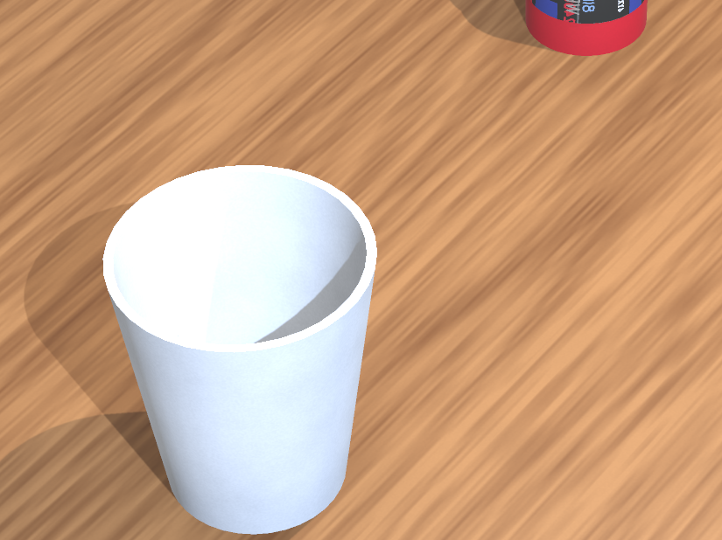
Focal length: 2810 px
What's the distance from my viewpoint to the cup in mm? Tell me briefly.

Around 878 millimetres.

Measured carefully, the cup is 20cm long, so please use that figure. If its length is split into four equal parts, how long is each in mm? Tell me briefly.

It works out to 50 millimetres.

